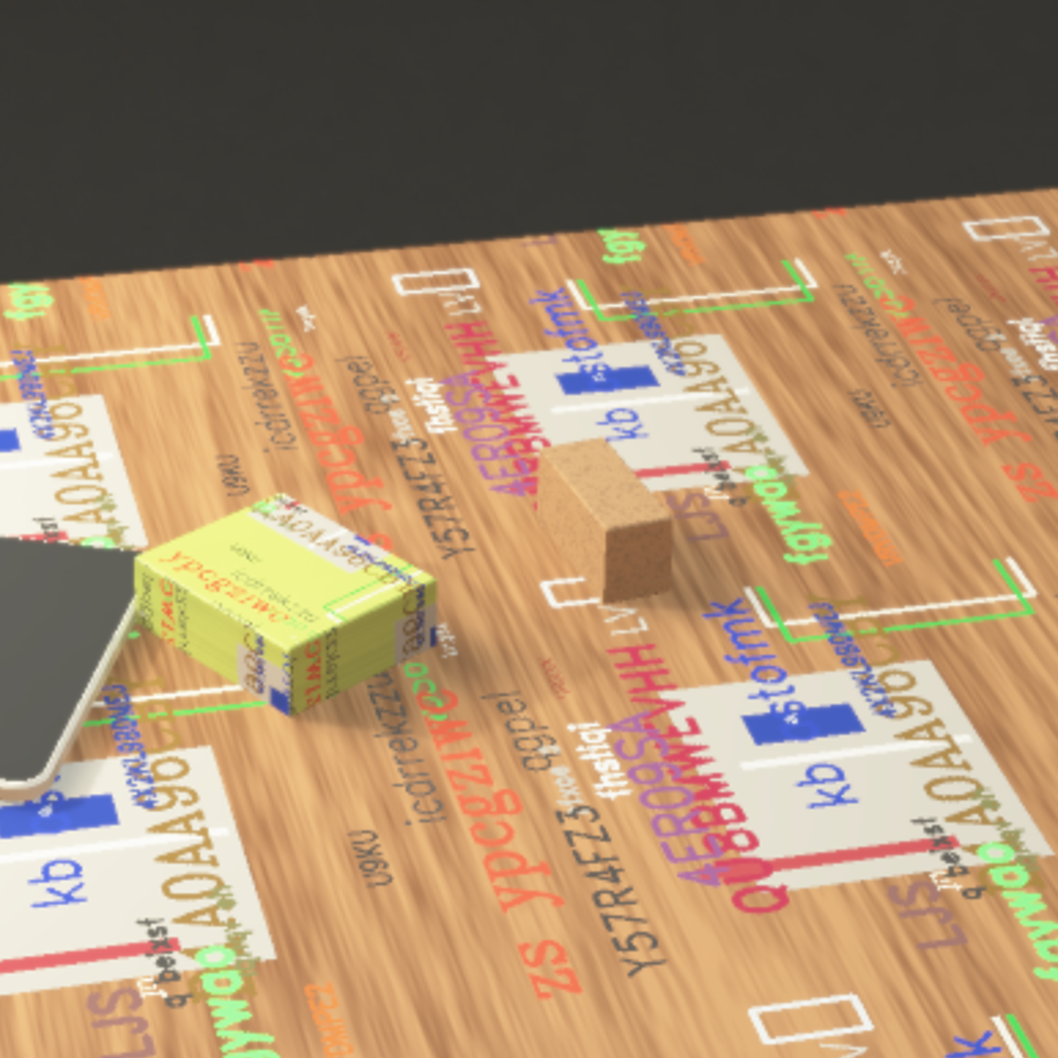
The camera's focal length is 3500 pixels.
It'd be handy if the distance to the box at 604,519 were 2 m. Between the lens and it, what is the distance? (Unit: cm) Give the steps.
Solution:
Real size ≈ 4.1 cm
Edge pixels: (562, 552), (646, 486)
Size in pixels = √((646 − 562)² + (552 − 486)²) = 107 px
Depth = focal length × real size / size in pixels = 3500 × 4.1 / 107 = 134.1 cm
